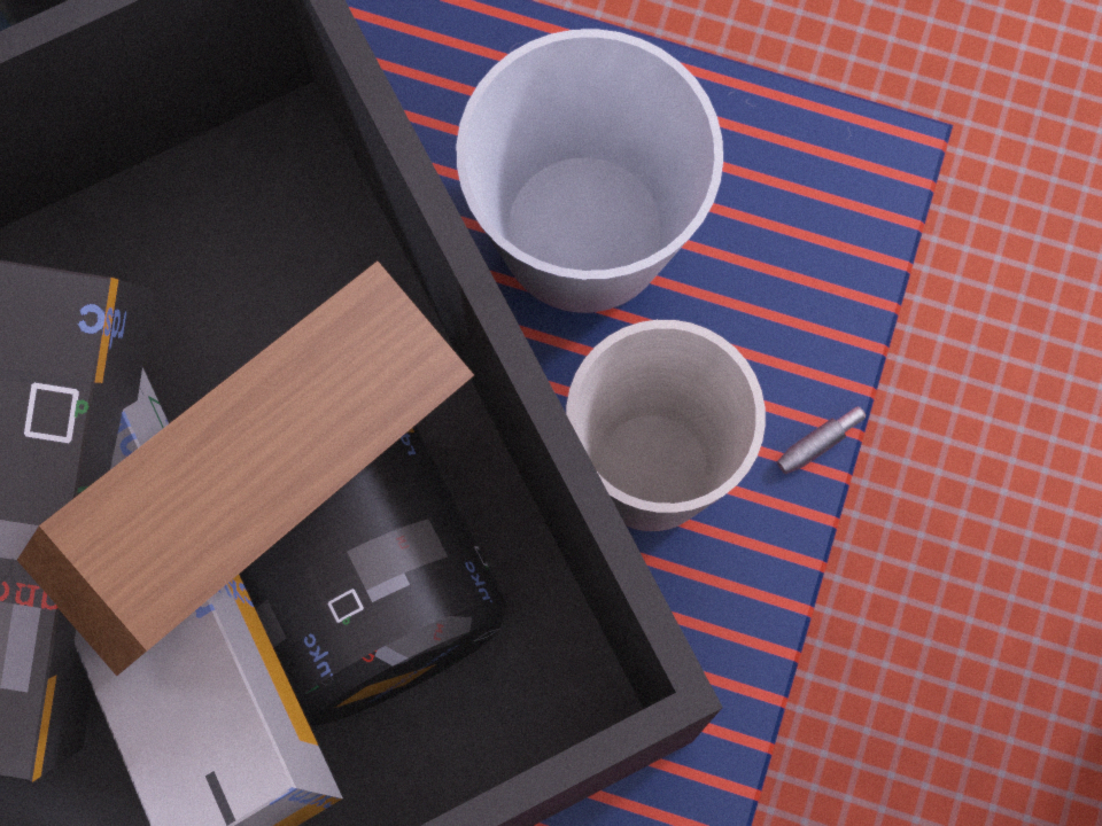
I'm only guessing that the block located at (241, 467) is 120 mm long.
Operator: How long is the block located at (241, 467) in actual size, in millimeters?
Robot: 140 mm
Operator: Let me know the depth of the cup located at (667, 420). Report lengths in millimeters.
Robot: 741 mm
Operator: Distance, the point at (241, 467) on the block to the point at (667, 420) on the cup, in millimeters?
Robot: 207 mm
